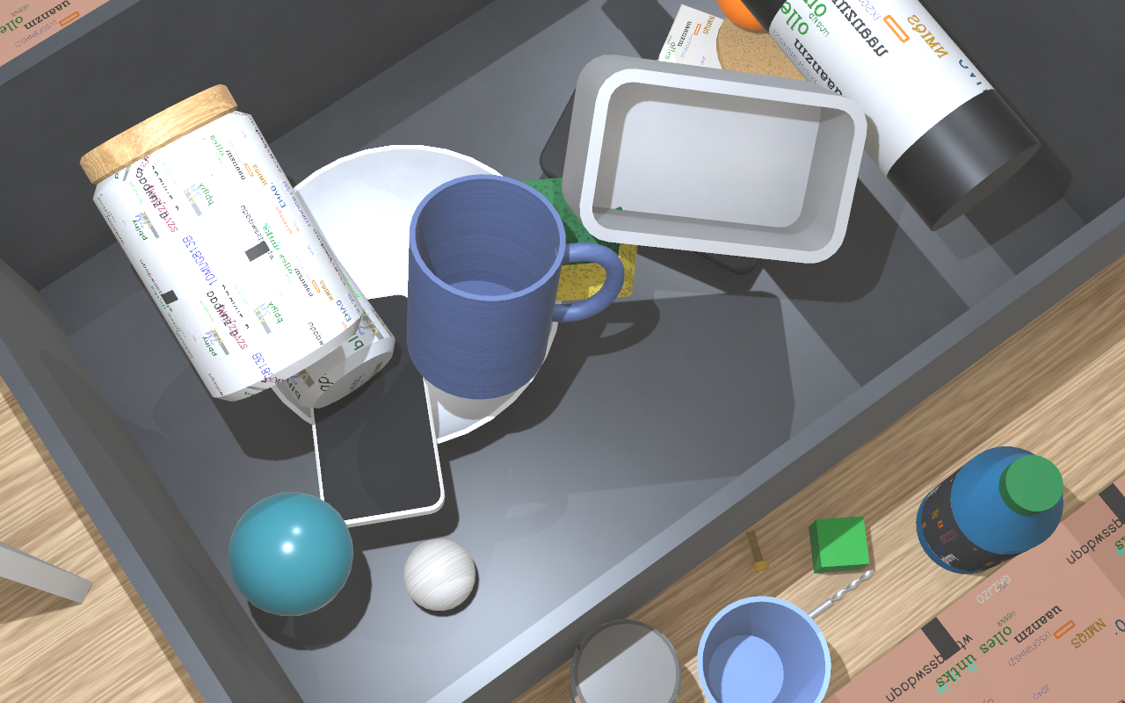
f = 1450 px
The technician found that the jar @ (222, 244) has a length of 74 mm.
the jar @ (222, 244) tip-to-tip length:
74 mm
